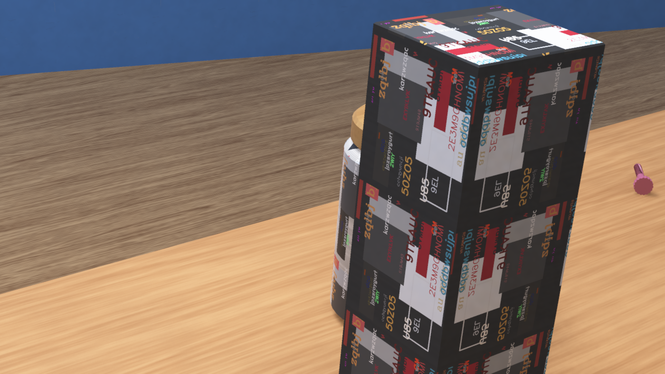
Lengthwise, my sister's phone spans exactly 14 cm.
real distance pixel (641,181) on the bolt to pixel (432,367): 41 cm
